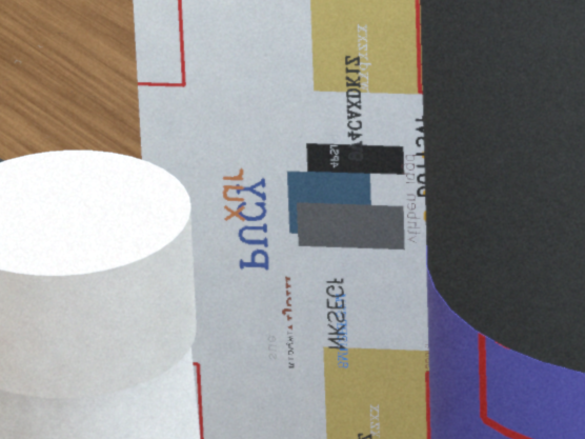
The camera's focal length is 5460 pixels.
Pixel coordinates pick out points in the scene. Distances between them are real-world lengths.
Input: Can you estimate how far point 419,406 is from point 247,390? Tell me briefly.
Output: Approximately 3.4 cm.
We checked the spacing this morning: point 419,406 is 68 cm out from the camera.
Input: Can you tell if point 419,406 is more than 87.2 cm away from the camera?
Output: No
